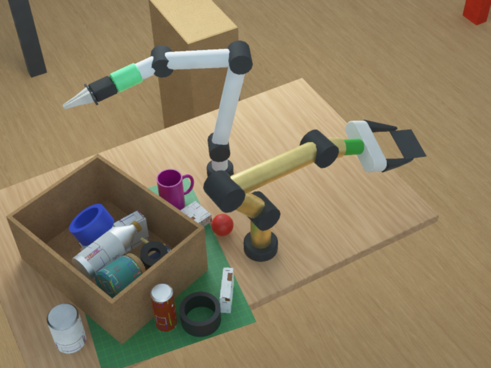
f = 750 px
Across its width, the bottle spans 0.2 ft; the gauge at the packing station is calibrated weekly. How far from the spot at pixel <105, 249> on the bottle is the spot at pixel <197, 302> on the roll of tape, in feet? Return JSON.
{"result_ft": 0.8}

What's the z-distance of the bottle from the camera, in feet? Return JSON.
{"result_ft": 5.4}

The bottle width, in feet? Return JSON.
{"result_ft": 0.2}

